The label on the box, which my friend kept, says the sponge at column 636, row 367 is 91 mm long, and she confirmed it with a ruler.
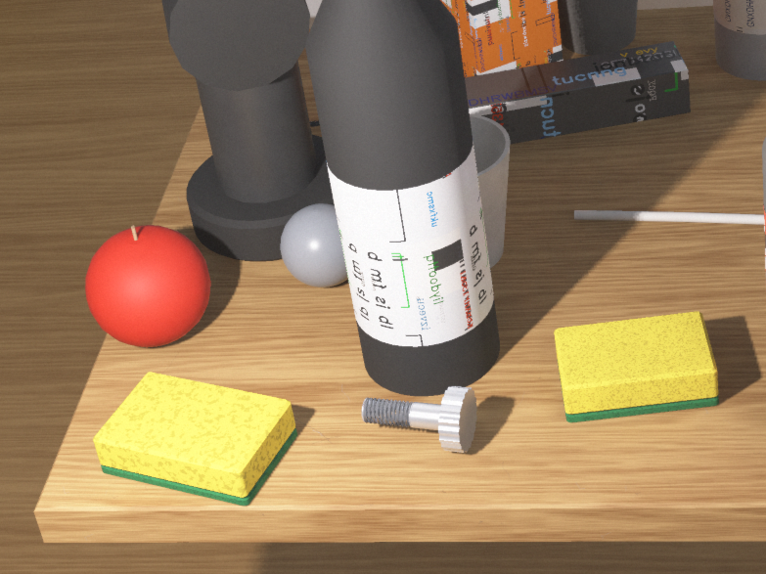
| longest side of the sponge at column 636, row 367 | 91 mm |
